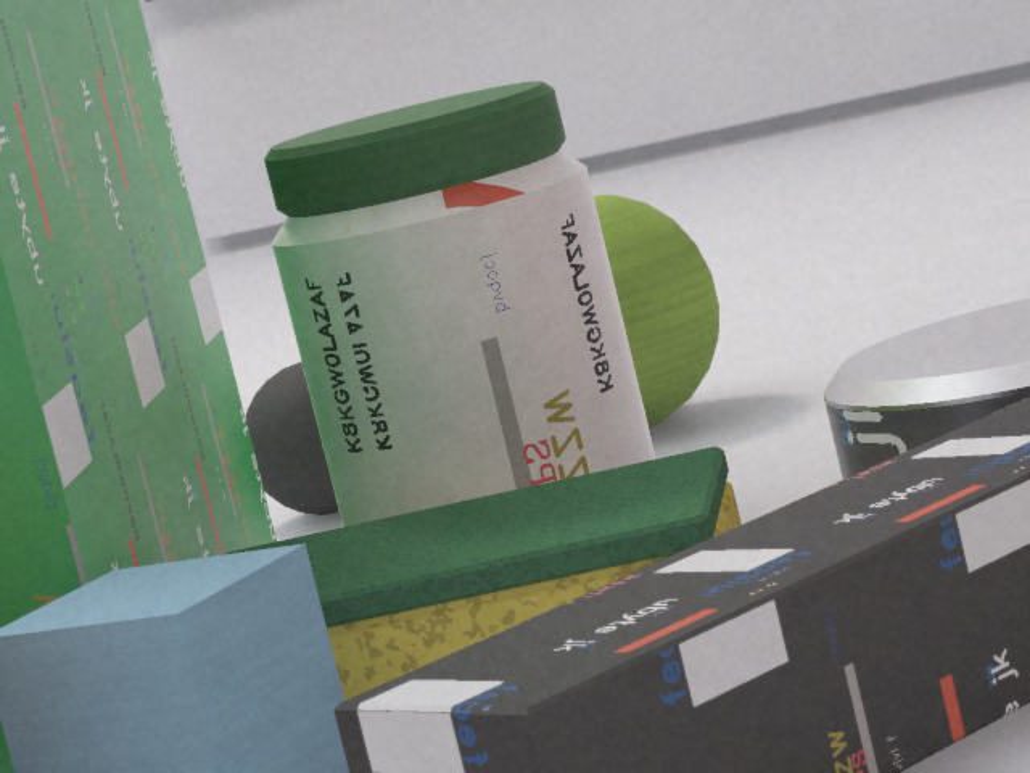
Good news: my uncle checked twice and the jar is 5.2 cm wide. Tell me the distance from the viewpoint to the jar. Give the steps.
Actual size: about 5.2 cm (given)
Edge pixels: (296, 338), (609, 264)
Apparent size = sqrt((609 - 296)^2 + (338 - 264)^2) = 322 px
Focal length: about 3460 px
Depth = focal length * actual size / apparent size = 3460 * 5.2 / 322 = 55.9 cm
